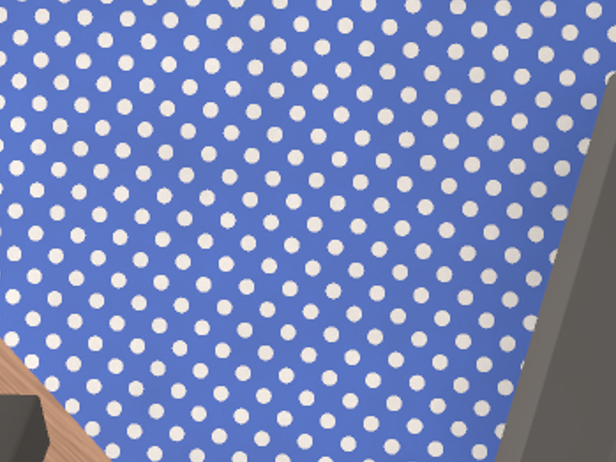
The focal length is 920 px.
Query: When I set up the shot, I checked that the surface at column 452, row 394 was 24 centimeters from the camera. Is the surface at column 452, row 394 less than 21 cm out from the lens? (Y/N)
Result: N
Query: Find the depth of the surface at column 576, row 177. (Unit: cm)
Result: 23.7 cm
